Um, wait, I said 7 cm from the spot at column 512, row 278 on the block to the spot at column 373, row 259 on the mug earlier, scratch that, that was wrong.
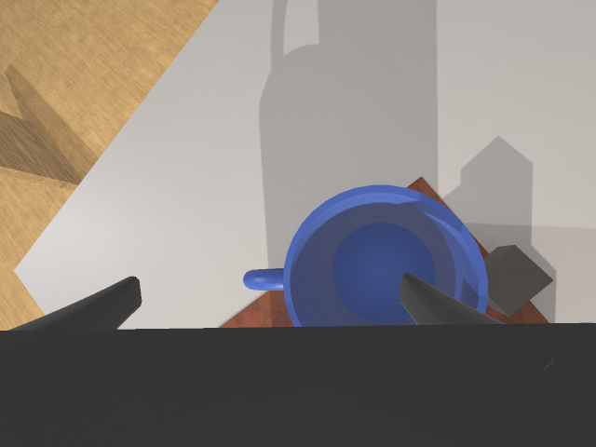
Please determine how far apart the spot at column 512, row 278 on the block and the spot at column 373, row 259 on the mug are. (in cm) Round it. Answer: Approx. 8 cm.
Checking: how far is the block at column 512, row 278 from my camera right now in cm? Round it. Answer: Approx. 19 cm.
